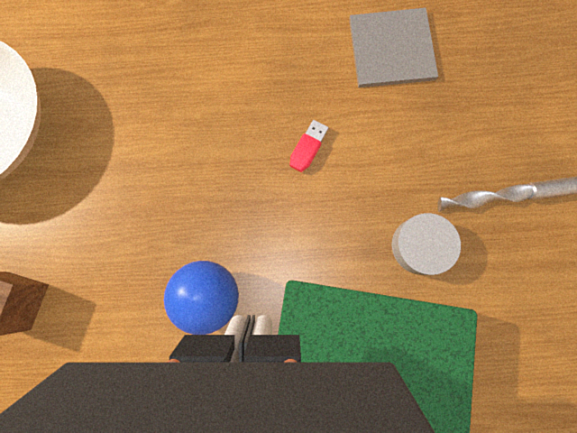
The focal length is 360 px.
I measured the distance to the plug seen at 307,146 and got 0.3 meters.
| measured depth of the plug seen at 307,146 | 0.3 meters |
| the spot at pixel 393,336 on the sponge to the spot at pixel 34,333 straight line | 0.283 meters |
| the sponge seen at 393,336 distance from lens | 0.249 meters |
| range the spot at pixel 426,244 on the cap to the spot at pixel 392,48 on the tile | 0.179 meters |
